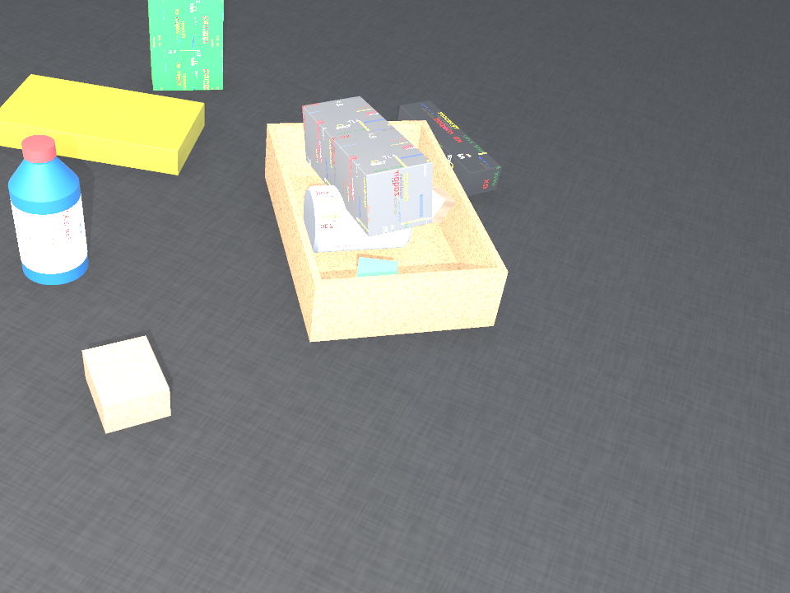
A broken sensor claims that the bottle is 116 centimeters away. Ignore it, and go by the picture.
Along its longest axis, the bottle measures 15 centimeters.
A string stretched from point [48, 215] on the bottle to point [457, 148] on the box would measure 52 centimeters.
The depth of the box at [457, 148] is 117 centimeters.
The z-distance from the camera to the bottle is 88 centimeters.
